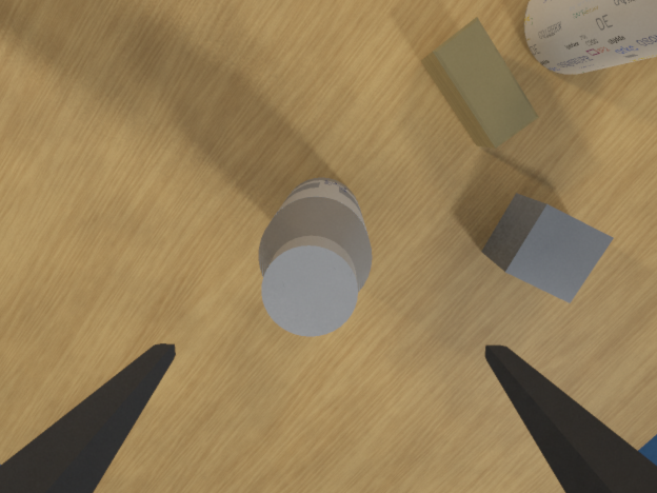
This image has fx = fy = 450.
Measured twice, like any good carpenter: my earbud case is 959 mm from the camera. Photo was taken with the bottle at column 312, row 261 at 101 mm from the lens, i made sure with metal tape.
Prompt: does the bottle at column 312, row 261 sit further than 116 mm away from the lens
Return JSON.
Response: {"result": false}

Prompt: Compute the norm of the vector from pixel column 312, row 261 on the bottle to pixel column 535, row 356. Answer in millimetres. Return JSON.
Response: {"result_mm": 154}

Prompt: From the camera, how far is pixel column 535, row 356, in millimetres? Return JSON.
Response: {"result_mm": 207}

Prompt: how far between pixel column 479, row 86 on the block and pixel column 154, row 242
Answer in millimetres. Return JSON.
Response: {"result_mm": 146}

